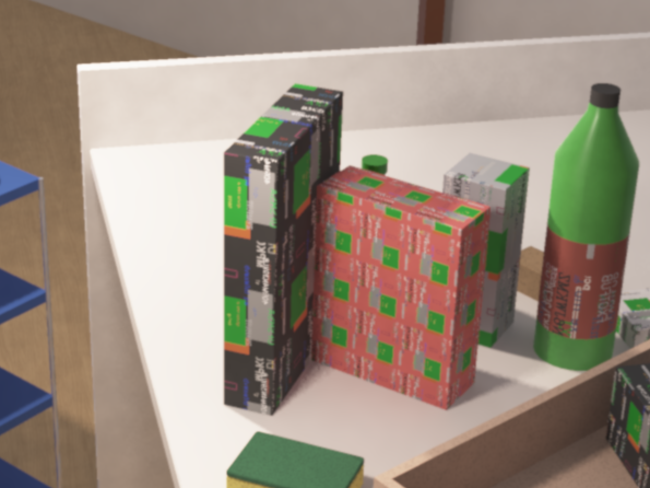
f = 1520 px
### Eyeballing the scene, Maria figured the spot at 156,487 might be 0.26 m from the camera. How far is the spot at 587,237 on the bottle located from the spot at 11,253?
roughly 2.46 m

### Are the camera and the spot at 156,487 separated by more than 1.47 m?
yes

